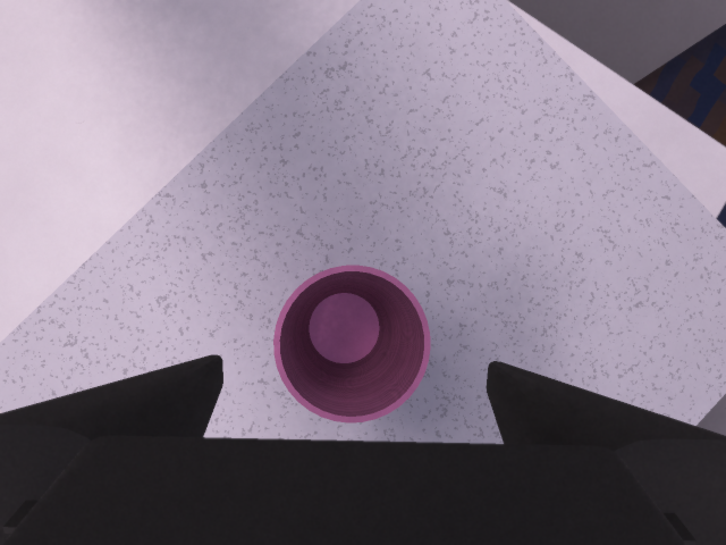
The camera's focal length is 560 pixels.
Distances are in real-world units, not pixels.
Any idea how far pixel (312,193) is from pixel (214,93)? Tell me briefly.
I'd say 9.4 cm.

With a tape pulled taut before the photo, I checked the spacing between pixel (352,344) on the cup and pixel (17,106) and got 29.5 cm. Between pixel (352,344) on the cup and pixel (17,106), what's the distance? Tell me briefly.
Based on your figure, 29.5 cm.

